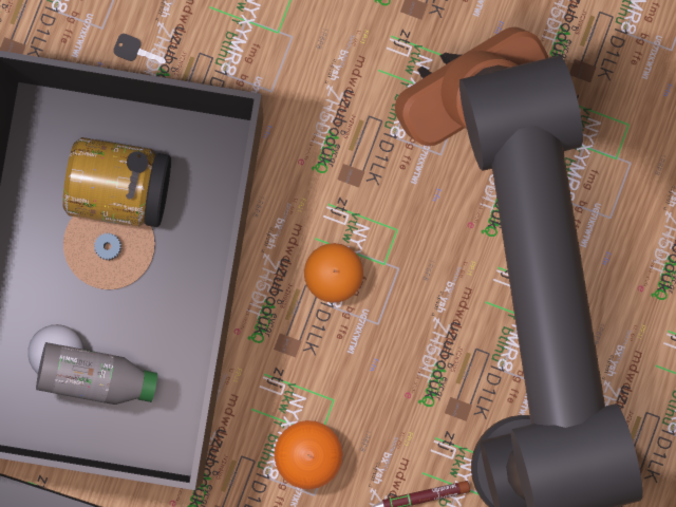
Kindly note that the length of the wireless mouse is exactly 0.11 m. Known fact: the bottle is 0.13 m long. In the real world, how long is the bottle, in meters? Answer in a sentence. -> The span of the bottle along its longest direction is 0.13 m.
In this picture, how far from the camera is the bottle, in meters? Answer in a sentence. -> The bottle is at a depth of 2.37 m.
